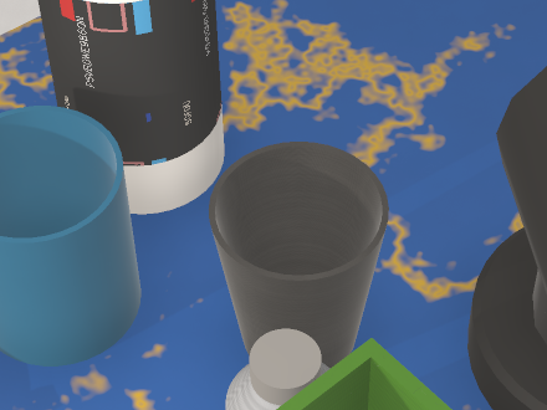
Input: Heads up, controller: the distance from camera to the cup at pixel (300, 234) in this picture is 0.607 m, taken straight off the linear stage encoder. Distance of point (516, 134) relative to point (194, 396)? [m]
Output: It comes to 0.165 m.
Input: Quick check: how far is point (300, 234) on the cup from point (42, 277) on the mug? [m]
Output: It comes to 0.107 m.
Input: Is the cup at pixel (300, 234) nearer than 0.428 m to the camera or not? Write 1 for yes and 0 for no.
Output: 0
